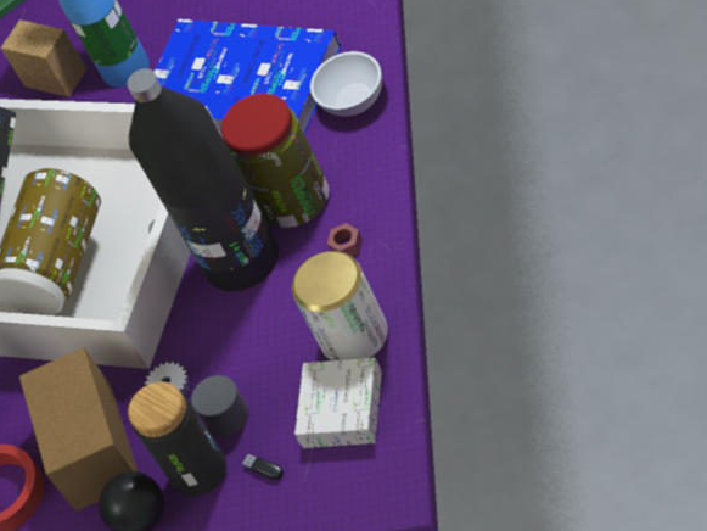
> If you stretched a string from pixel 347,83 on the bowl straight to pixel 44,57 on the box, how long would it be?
1.2 feet
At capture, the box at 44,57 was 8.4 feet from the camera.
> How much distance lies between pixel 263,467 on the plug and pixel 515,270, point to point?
4.3 feet
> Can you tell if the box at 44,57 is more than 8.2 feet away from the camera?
yes
